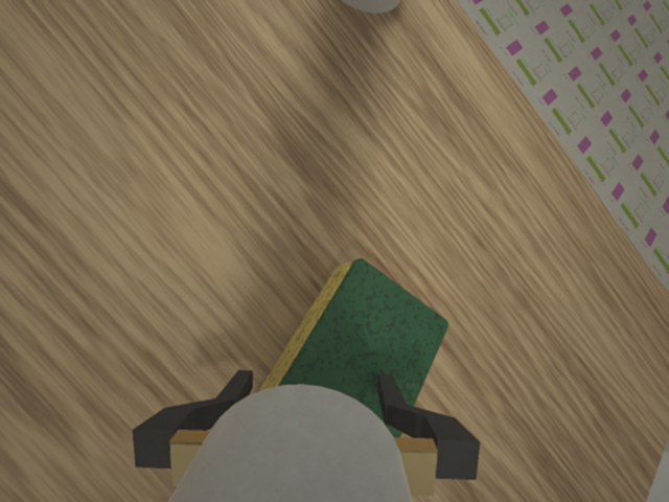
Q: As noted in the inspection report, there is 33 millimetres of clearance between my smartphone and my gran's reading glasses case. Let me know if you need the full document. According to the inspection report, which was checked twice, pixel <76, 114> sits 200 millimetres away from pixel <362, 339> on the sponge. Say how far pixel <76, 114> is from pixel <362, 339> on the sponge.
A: 200 millimetres
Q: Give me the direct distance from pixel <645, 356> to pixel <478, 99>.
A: 294 millimetres
